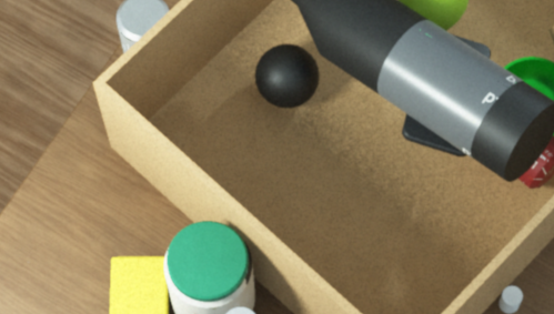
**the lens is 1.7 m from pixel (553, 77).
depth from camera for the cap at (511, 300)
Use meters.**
1.7

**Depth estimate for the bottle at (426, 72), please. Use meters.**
1.6

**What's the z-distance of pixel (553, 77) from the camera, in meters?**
1.7

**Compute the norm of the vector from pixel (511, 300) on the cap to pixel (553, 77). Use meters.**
0.2

